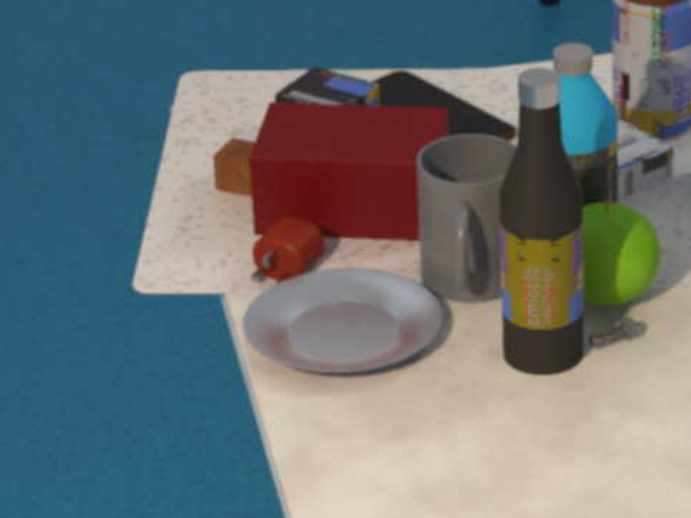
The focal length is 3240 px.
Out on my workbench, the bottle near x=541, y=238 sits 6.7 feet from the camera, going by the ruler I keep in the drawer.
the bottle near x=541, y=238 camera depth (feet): 6.7
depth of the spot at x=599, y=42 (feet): 12.5
